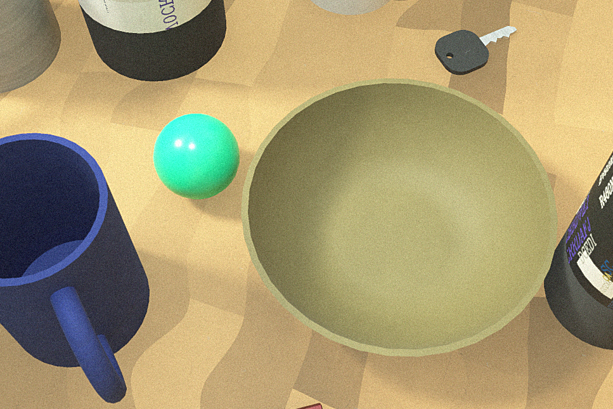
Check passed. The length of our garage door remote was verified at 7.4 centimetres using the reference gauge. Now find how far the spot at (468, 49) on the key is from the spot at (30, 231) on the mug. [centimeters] Around 25.1 centimetres.
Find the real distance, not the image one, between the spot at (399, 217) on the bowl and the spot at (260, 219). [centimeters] Close to 7.3 centimetres.
